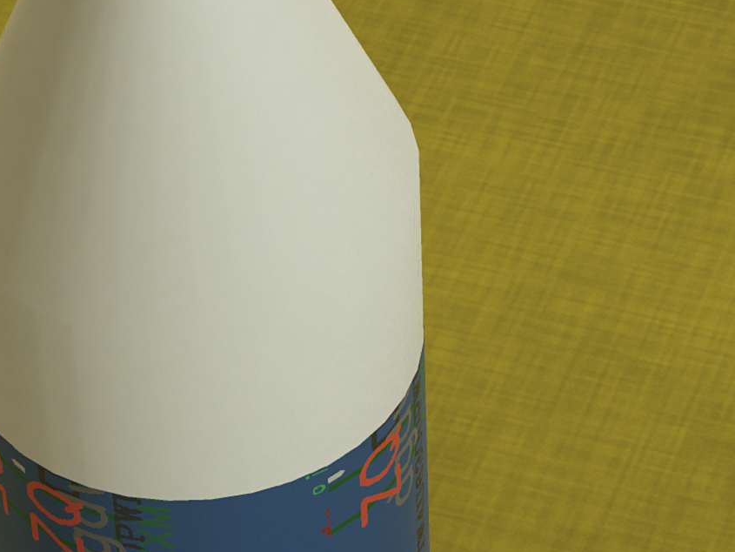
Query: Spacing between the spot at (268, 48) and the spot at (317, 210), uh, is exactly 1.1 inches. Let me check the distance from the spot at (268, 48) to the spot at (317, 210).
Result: 1.1 inches.
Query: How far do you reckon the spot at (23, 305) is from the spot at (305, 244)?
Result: 1.8 inches.
